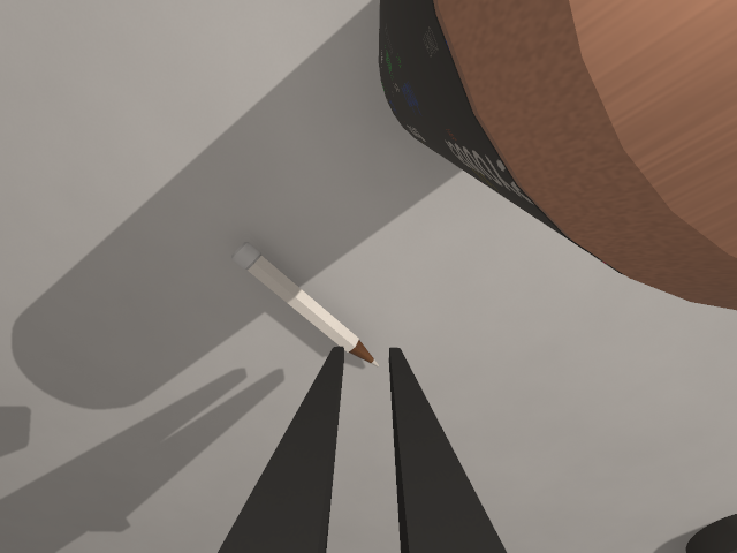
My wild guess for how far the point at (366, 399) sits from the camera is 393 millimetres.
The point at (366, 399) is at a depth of 195 millimetres.
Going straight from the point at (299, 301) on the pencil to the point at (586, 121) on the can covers 144 millimetres.
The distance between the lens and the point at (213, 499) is 247 millimetres.
